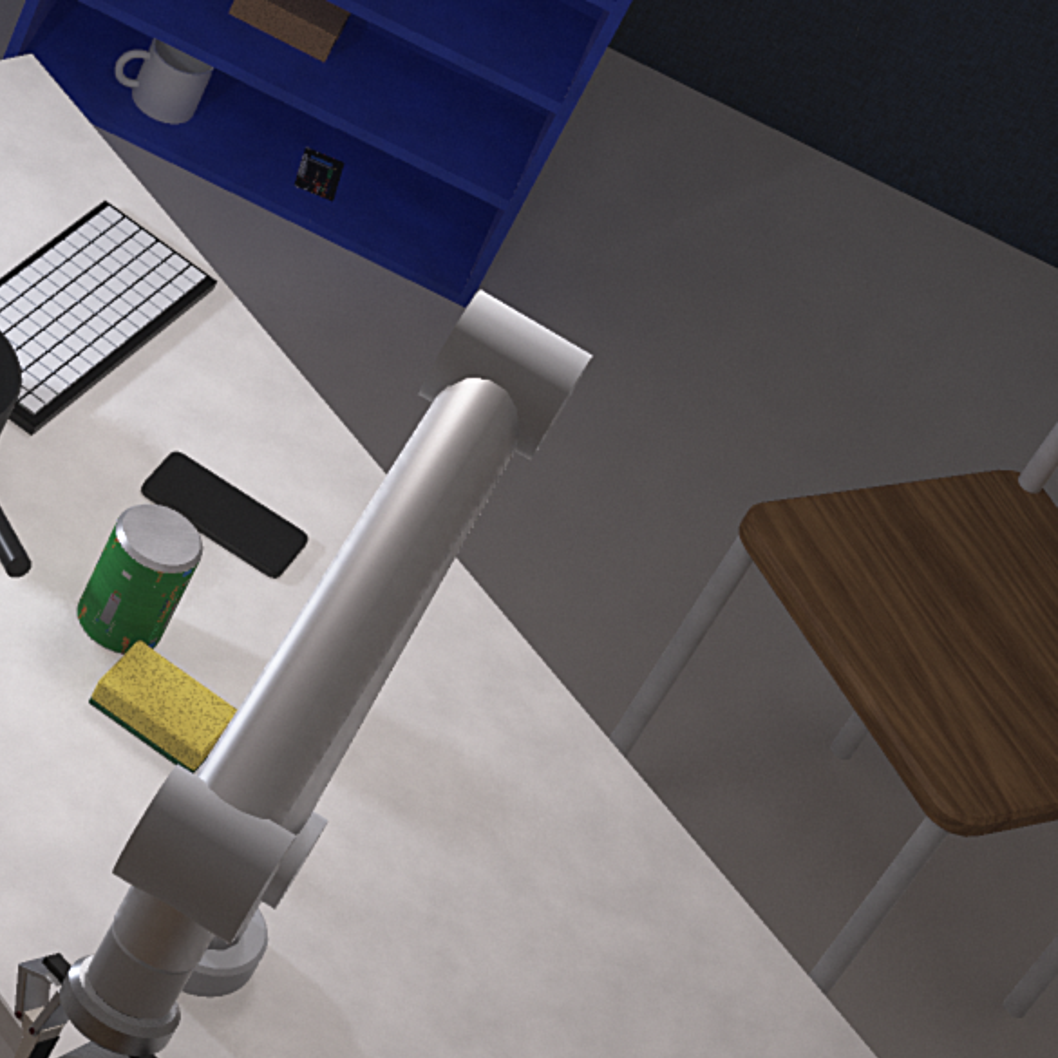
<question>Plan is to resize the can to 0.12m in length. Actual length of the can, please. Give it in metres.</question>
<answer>0.13m</answer>
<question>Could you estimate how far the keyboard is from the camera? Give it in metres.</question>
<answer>3.44m</answer>
